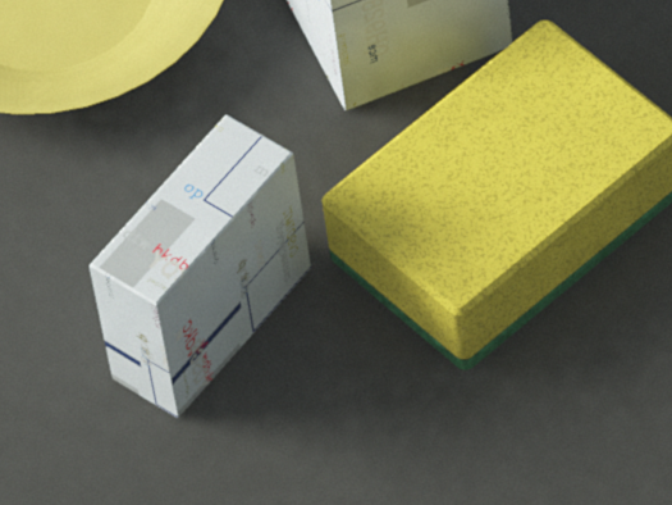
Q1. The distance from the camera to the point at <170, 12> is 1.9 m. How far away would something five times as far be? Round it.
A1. That would be 9.5 m.

